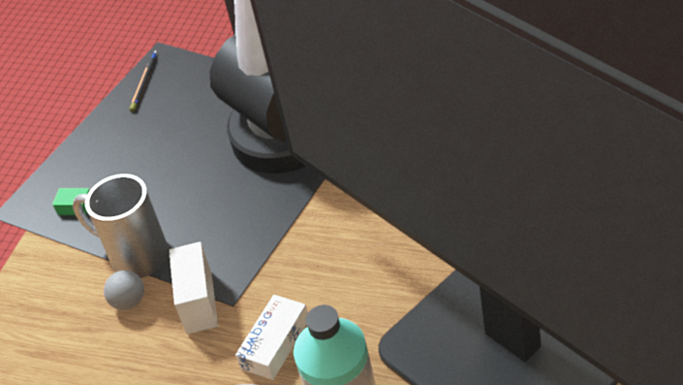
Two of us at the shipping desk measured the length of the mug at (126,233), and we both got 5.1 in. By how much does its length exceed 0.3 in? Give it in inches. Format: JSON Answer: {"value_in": 4.8}
